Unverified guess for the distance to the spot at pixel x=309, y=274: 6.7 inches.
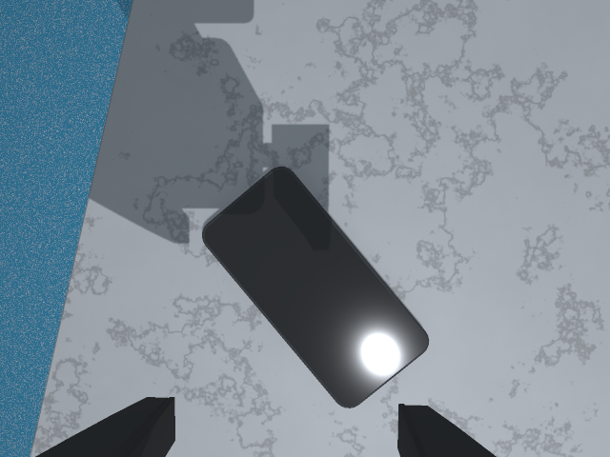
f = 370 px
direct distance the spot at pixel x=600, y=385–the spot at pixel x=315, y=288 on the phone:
7.9 inches
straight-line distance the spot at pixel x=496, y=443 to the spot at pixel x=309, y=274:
6.7 inches
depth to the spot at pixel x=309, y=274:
9.3 inches
